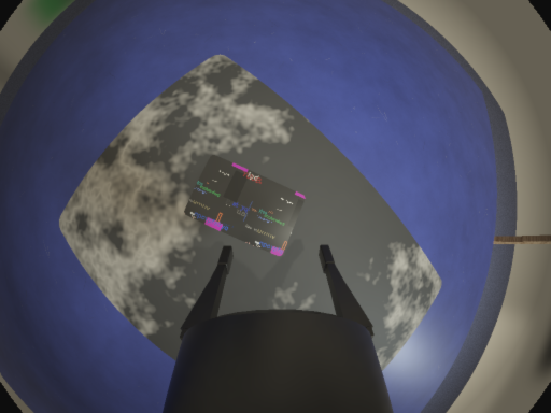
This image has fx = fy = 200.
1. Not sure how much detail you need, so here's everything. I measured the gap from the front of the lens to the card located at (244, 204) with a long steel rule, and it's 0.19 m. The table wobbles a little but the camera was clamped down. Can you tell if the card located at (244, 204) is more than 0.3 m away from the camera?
Nope.
